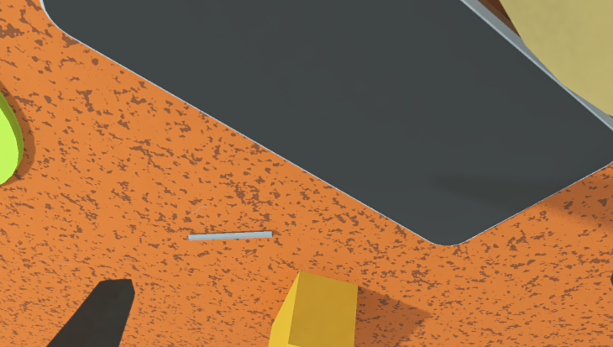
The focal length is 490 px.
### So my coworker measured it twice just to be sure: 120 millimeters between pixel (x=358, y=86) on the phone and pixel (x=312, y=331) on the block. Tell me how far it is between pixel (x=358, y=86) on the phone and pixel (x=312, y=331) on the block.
120 millimeters.

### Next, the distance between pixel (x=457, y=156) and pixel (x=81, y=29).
116 millimeters.

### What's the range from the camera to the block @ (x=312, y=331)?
212 millimeters.

